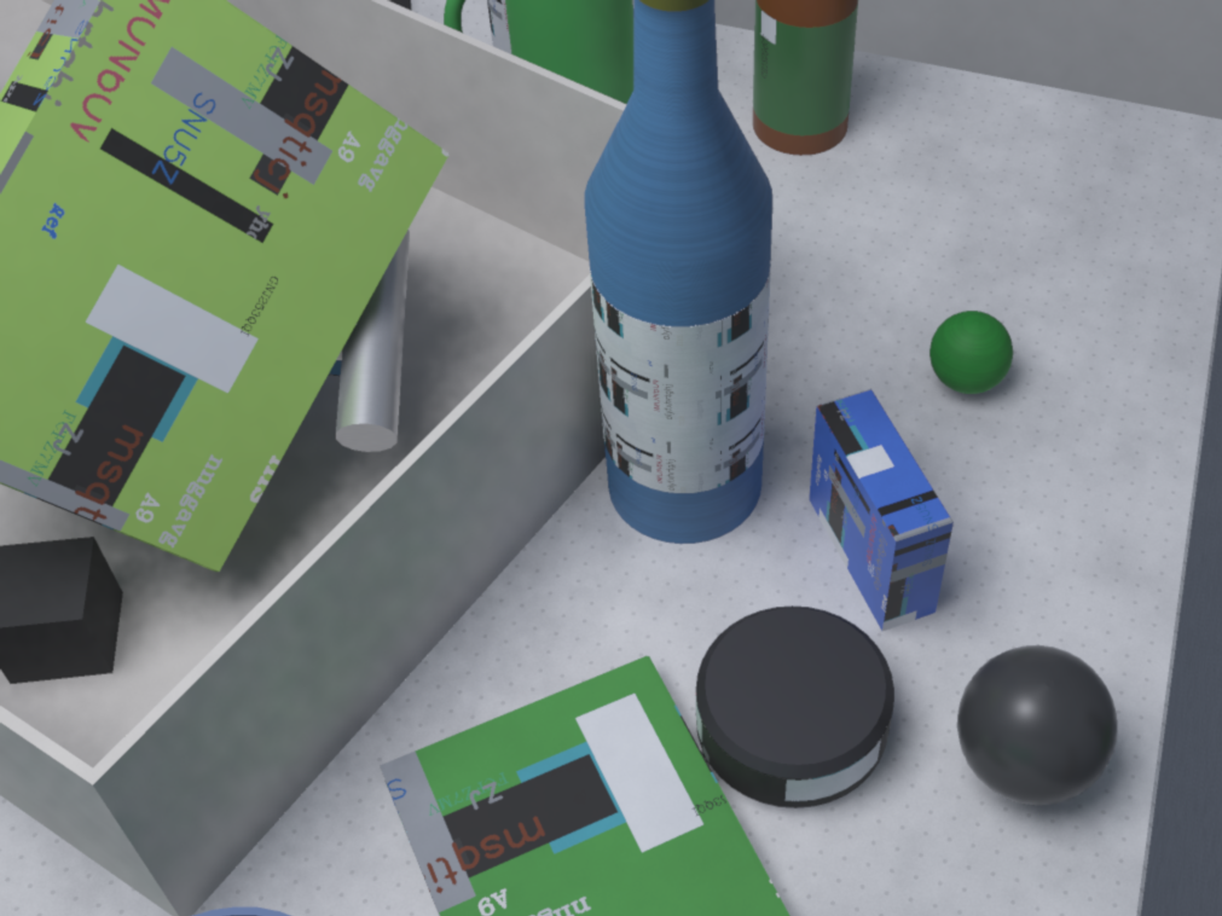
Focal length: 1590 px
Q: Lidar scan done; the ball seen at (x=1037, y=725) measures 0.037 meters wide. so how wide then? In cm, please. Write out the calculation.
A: True span ≈ 3.7 cm (as stated)
No estimate is needed, so the answer is 3.7 cm.
